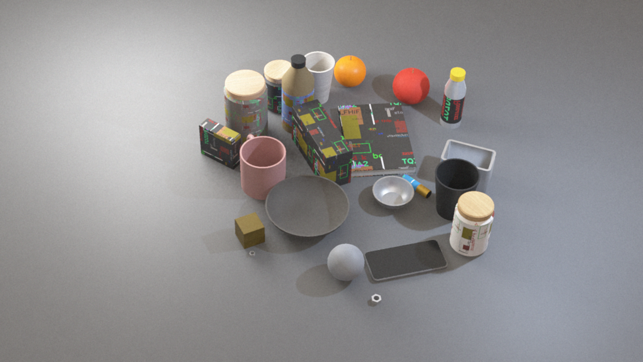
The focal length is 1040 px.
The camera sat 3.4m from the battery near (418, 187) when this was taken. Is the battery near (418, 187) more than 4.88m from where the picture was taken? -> no
